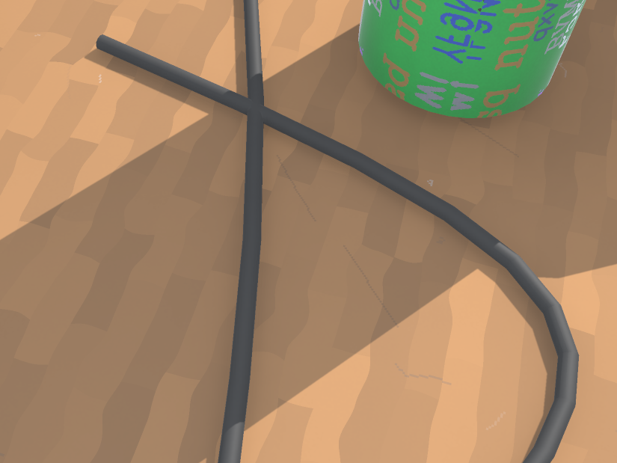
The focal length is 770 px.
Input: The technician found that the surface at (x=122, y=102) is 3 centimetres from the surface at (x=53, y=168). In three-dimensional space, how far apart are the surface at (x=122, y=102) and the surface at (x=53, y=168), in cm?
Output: 3 centimetres.
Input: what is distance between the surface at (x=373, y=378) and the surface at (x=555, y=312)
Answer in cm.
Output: Approximately 4.8 centimetres.
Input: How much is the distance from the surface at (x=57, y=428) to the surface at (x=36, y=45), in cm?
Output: Approximately 12.4 centimetres.
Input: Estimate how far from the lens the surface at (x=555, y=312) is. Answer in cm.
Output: Approximately 18.8 centimetres.
